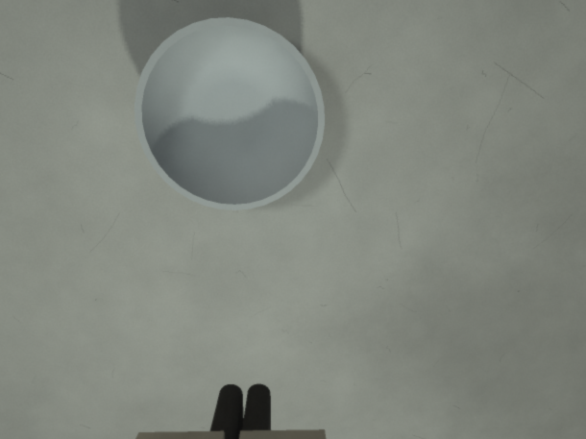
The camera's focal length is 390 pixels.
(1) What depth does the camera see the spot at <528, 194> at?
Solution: 23.6 centimetres
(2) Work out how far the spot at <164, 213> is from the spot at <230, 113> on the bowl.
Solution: 6.7 centimetres
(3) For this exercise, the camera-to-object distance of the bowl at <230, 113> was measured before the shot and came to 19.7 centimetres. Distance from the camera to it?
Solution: 19.7 centimetres
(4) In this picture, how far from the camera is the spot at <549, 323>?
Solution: 27.6 centimetres
